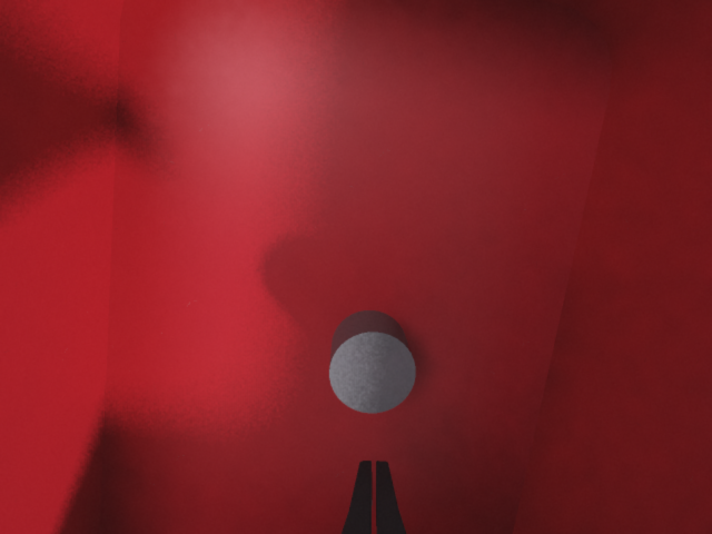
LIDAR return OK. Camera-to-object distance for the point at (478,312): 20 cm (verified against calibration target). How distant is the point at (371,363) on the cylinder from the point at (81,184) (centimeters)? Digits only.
11.2
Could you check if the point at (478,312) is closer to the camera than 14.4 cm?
no
